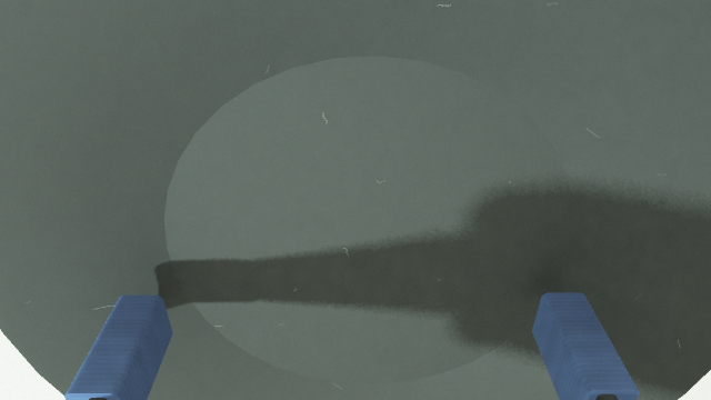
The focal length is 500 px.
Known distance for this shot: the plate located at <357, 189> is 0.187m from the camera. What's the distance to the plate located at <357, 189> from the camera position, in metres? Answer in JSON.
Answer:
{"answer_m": 0.187}
